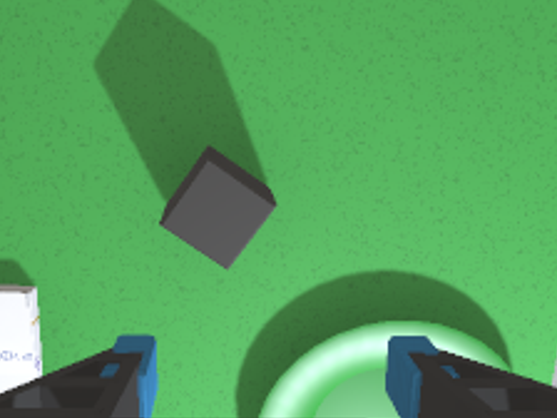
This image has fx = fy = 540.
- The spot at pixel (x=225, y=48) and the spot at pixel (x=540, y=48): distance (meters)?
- I'd say 0.15 metres.
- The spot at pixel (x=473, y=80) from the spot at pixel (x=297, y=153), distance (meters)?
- It's about 0.091 metres.
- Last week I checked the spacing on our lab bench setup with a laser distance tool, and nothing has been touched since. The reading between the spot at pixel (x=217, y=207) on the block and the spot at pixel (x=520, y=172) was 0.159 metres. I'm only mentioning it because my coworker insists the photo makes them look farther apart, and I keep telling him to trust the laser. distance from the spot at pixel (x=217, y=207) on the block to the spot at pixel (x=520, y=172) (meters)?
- It comes to 0.159 metres.
